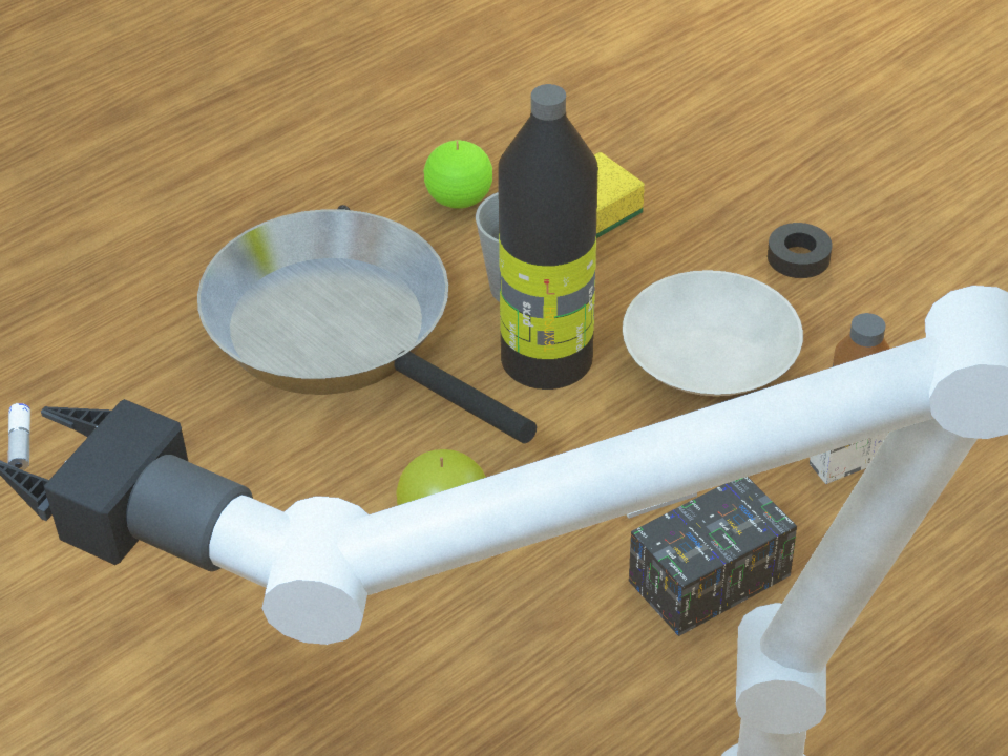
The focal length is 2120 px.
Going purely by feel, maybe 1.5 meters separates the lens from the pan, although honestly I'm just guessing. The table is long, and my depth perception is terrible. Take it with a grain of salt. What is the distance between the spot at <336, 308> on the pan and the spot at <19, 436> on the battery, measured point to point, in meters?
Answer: 0.66 meters
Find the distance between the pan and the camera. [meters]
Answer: 2.07 meters
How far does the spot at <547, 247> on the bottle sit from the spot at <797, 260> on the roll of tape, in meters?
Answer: 0.33 meters
